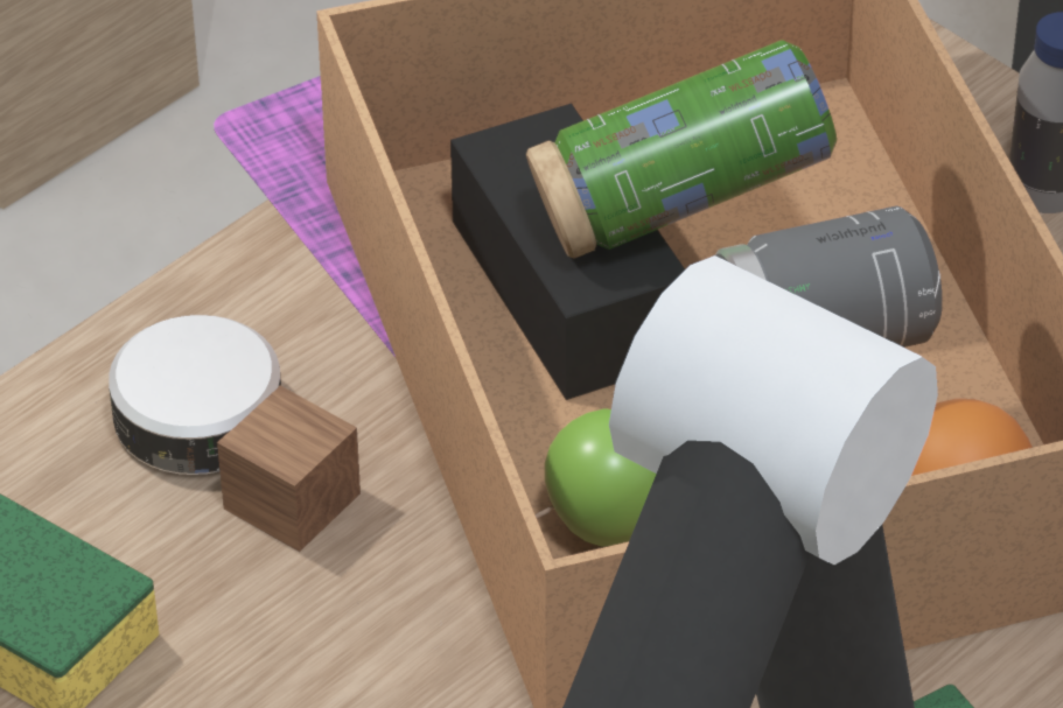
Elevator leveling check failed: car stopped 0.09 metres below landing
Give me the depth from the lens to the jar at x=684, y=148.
1.93 metres
